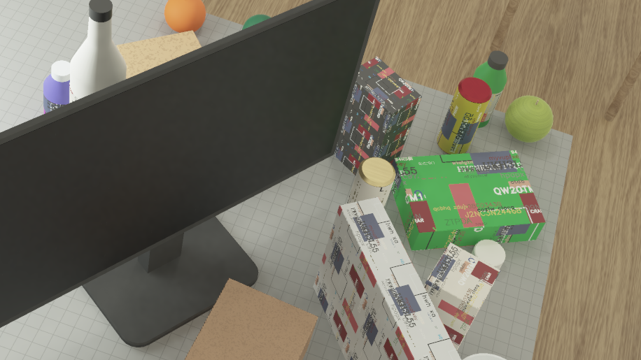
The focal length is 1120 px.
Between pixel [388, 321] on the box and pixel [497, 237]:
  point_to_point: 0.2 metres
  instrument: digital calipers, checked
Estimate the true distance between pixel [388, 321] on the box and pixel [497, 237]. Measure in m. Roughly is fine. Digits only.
0.2
